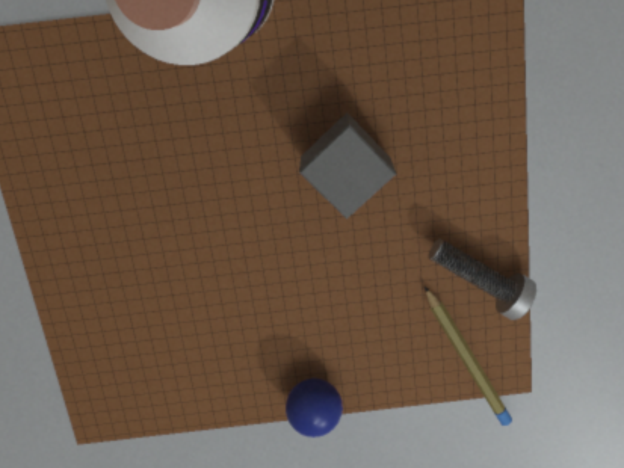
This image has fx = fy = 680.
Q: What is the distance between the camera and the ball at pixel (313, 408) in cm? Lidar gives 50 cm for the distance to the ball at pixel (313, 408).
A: It's 50 cm.
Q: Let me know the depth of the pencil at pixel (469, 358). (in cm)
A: 51.8 cm from the camera.
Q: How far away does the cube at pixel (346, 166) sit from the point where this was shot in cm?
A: 43.1 cm.
